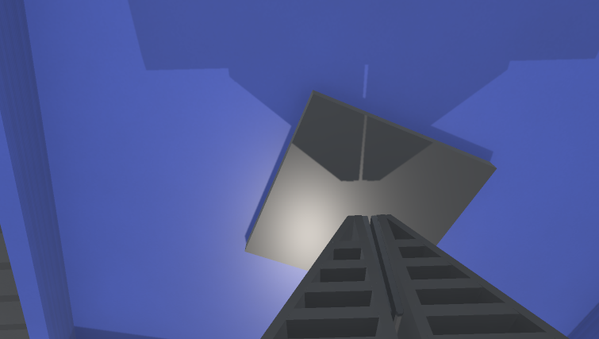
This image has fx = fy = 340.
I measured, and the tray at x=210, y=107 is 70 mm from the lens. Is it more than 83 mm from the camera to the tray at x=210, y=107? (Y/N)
N
